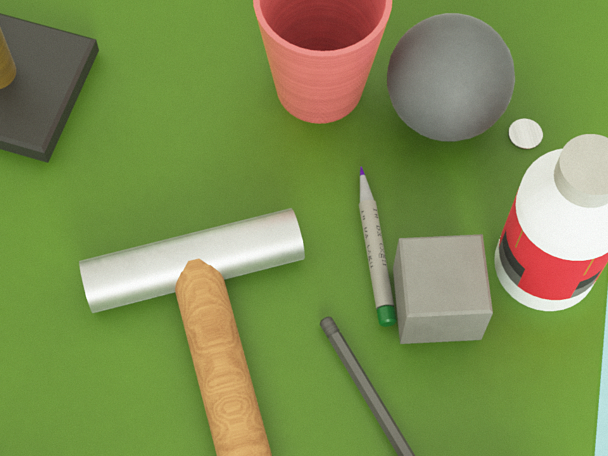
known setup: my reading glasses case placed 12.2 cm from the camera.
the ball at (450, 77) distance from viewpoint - 59.4 cm
